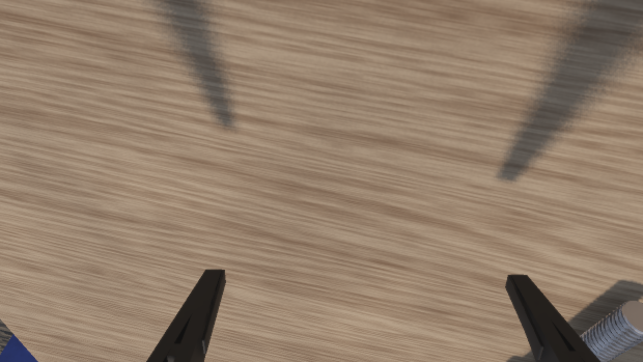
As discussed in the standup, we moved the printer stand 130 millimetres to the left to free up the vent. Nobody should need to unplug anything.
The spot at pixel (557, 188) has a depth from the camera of 142 millimetres.
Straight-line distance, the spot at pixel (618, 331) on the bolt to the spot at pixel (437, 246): 62 millimetres.
